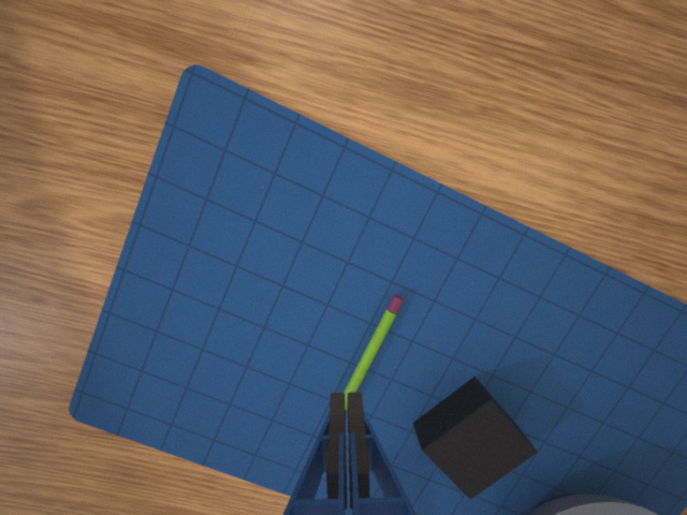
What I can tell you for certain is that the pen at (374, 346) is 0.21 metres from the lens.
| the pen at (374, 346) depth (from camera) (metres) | 0.21 |
